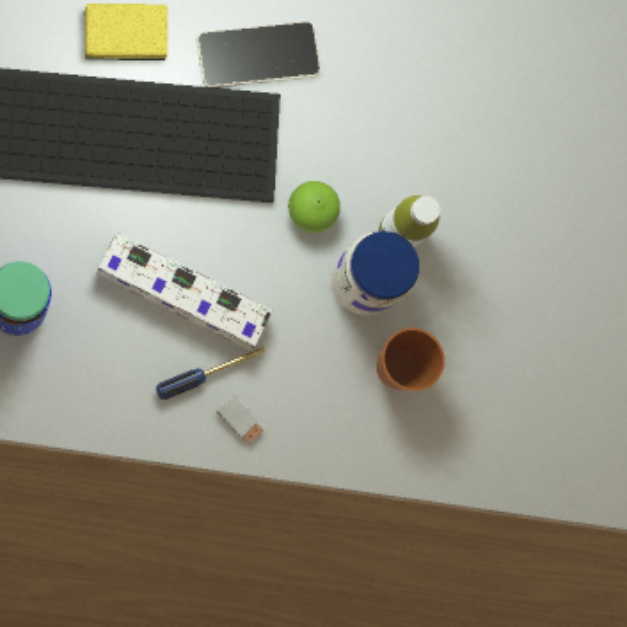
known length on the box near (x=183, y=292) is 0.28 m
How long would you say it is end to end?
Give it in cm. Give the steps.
Real span = 28.0 cm (from the question)
There's nothing to calculate: the length is 28.0 cm.
